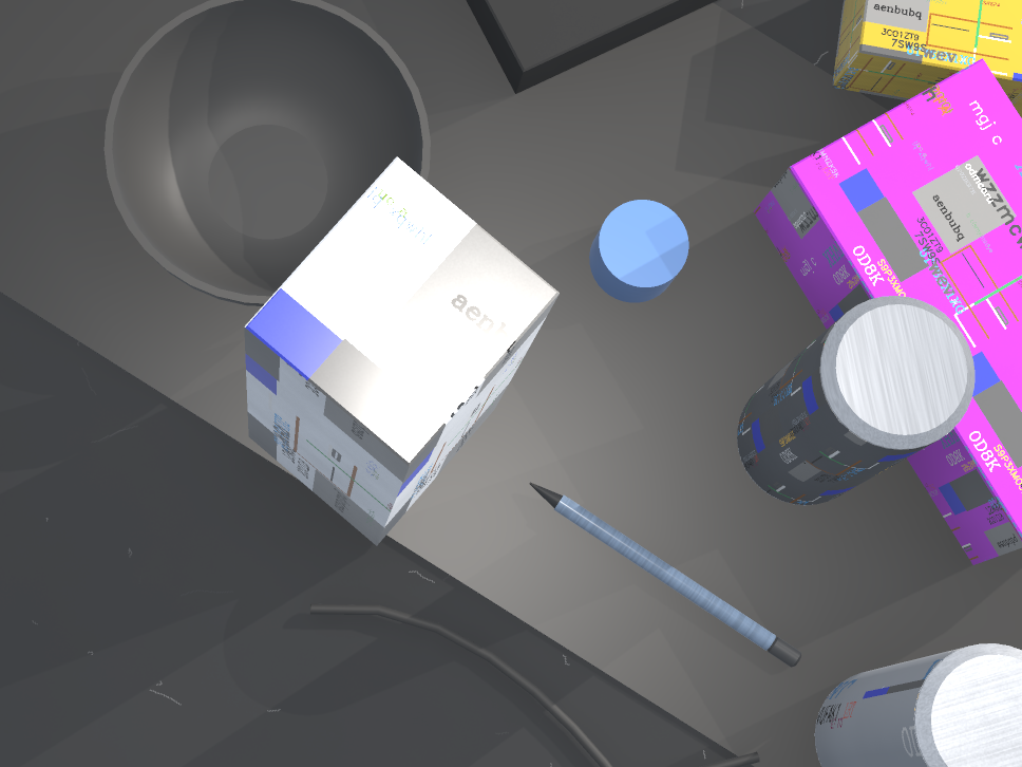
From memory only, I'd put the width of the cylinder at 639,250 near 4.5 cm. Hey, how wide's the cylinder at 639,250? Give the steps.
Distance ~ 81.1 cm
Edge pixels: (603, 224), (674, 277)
Size in pixels = sqrt((674 - 603)**2 + (277 - 224)**2) = 89 px
Focal length ~ 2070 px
True size = distance * size in pixels / focal length = 81.1 * 89 / 2070 = 3.5 cm
